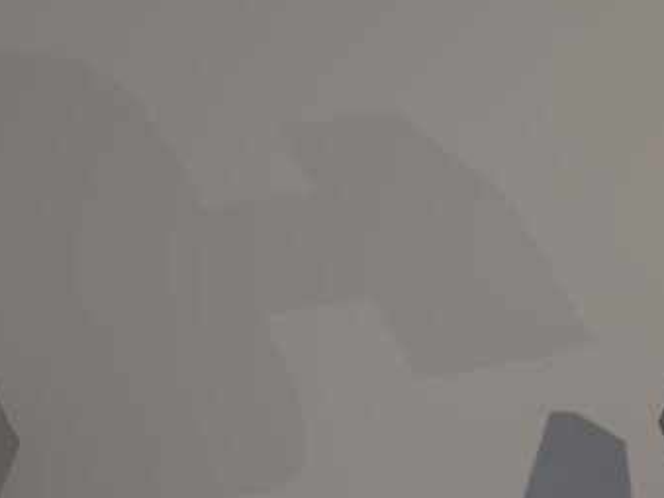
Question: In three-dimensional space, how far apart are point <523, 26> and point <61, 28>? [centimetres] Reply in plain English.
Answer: Between point <523, 26> and point <61, 28>, the distance is 9.4 centimeters.

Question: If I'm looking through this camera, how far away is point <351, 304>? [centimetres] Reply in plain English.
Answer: The camera sees point <351, 304> at a depth of 13 centimeters.

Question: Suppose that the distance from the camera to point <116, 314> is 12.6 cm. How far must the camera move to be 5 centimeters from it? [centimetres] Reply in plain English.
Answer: It works out to 7.6 centimeters.

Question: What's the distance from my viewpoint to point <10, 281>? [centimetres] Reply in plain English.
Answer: The camera sees point <10, 281> at a depth of 12.6 centimeters.

